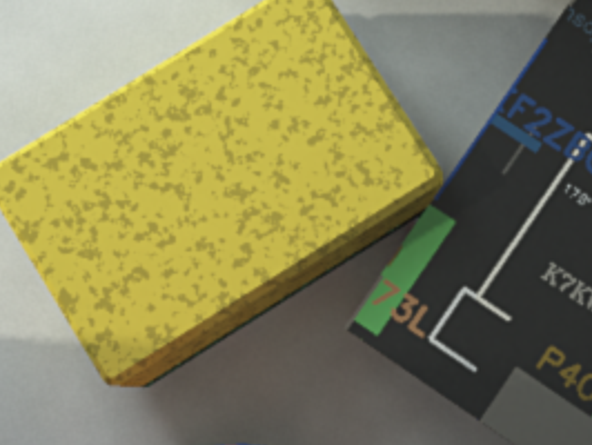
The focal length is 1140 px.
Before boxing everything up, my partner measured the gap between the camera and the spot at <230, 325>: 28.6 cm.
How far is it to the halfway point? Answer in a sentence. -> That comes to 14.3 cm.
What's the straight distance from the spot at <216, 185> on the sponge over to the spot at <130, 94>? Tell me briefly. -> Straight line: 3.1 cm.
